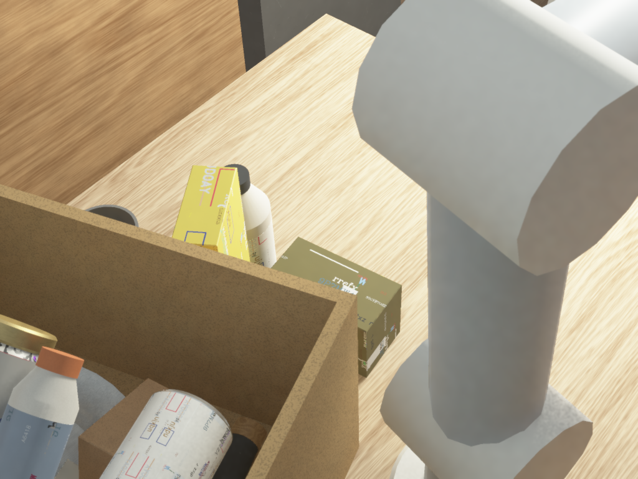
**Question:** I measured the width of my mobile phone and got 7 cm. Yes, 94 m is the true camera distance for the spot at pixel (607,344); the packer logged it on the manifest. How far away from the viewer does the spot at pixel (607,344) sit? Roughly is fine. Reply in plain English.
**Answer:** Roughly 94 cm. The 94 m figure must have the wrong number or unit.

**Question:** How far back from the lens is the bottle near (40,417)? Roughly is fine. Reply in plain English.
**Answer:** About 65 cm from the camera.

